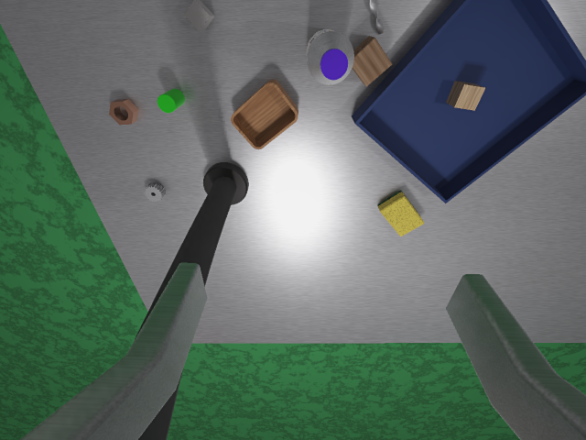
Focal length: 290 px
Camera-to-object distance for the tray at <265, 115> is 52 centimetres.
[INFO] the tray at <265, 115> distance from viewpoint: 52 centimetres
